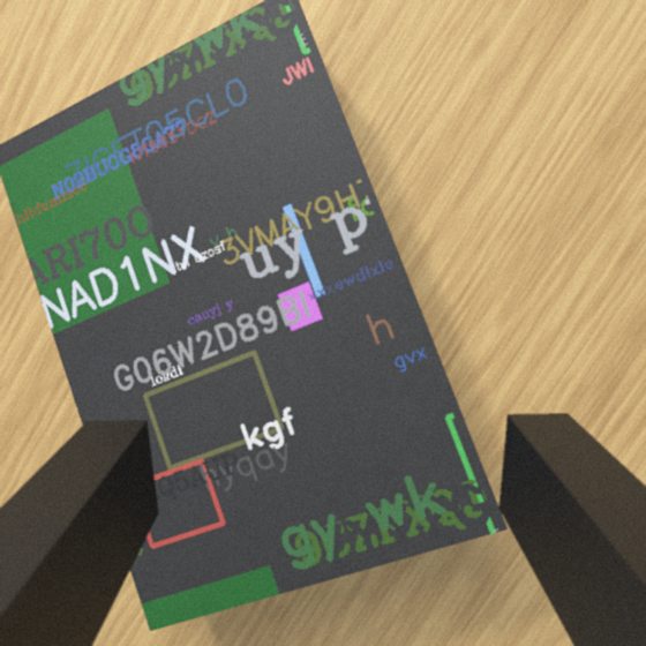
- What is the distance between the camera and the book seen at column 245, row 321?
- Approx. 16.1 cm.
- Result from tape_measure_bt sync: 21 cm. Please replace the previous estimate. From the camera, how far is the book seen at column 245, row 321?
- 21 cm.
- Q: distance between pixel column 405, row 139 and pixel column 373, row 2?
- Approx. 6.9 cm.
